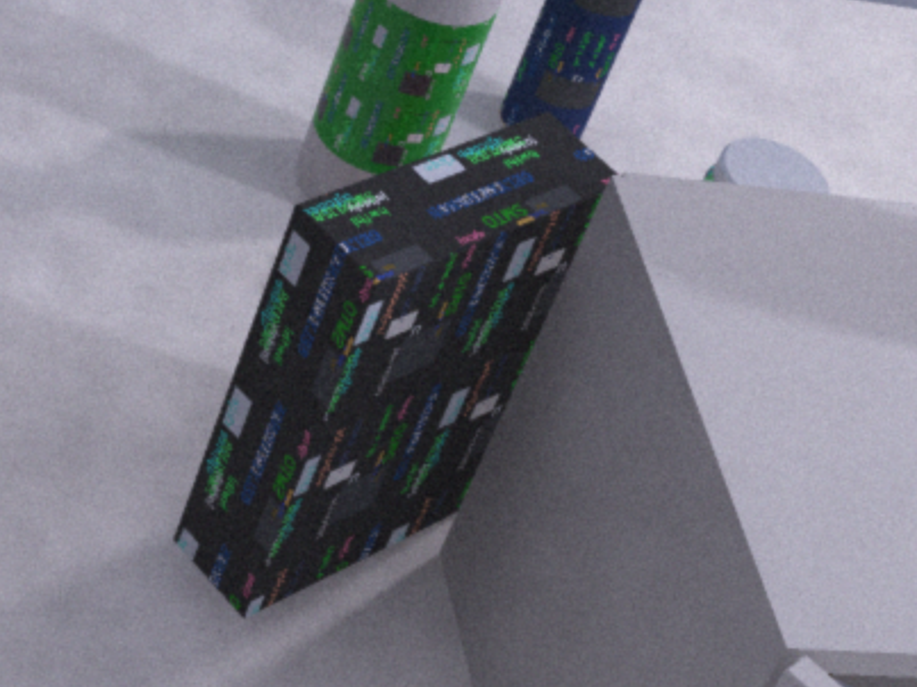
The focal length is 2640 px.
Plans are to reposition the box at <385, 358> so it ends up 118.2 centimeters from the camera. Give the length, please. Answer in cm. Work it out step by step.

Depth ≈ 123.3 cm
Endpoints: (255, 612), (481, 138)
Size in pixels = √((481 − 255)² + (612 − 138)²) = 525 px
True size = depth × size in pixels ÷ focal length = 123.3 × 525 ÷ 2640 = 24.5 cm
